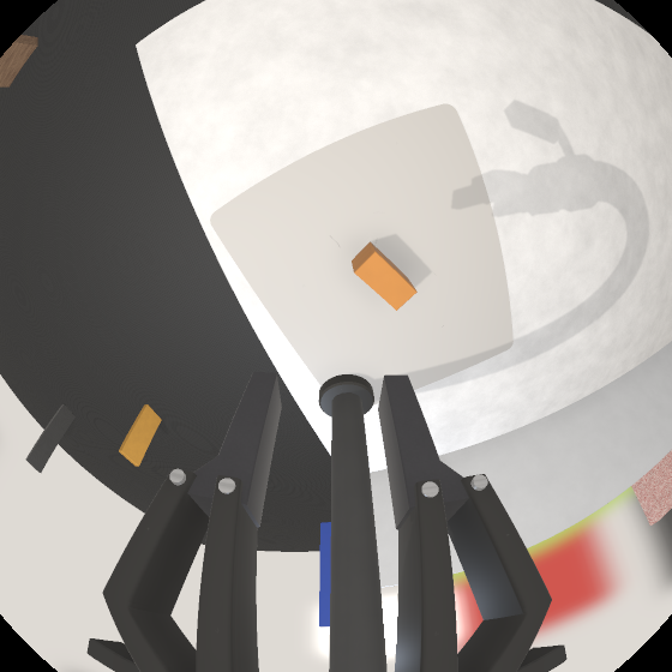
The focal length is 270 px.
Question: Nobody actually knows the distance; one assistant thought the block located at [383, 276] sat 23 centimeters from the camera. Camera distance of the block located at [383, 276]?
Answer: The depth of the block located at [383, 276] is 28.4 centimeters.

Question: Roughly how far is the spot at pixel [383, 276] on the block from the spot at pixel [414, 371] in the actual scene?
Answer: A straight line from the spot at pixel [383, 276] on the block to the spot at pixel [414, 371] would be 19.4 centimeters long.

